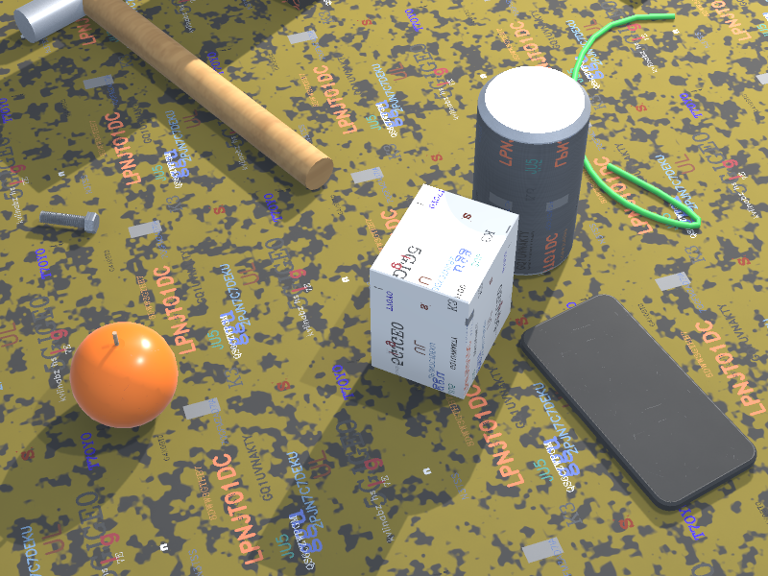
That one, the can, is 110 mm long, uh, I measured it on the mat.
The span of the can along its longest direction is 110 mm.
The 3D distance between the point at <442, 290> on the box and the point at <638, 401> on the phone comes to 118 mm.
